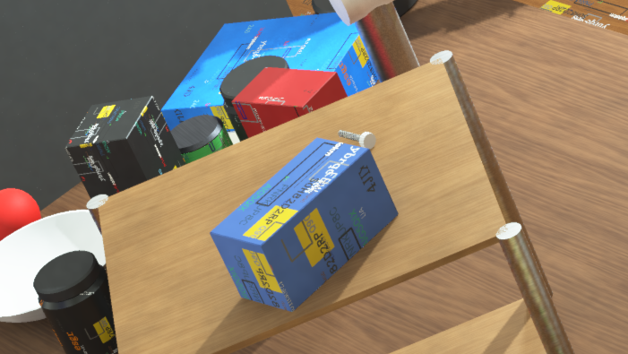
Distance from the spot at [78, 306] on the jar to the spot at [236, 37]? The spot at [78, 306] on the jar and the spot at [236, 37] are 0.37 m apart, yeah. 0.37 m.
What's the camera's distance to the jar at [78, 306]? 2.11 m.
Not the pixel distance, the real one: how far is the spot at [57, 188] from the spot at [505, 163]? 0.63 m.
